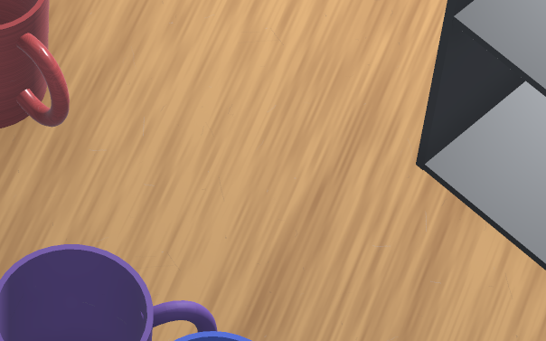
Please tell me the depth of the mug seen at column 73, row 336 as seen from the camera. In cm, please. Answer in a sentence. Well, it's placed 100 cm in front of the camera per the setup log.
It's 100 centimeters away.
